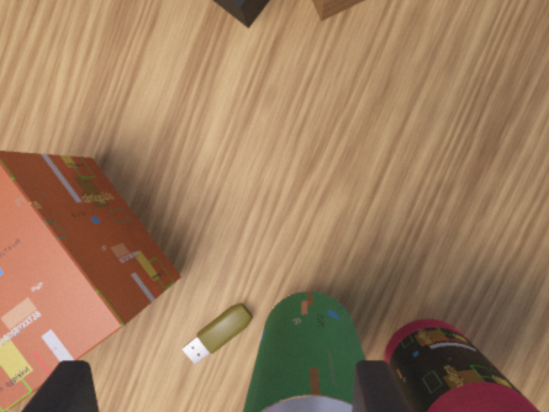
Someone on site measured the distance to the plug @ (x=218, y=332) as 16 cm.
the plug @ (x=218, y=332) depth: 16 cm
